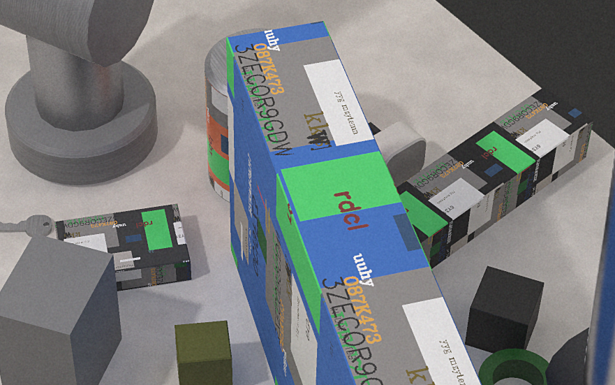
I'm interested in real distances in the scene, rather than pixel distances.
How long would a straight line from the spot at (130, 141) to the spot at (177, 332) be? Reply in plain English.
The spot at (130, 141) and the spot at (177, 332) are 17.9 cm apart.
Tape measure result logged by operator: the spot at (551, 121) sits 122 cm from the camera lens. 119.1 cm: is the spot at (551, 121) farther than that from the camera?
yes
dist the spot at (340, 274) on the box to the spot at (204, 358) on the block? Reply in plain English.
From the spot at (340, 274) on the box to the spot at (204, 358) on the block it is 19.6 cm.
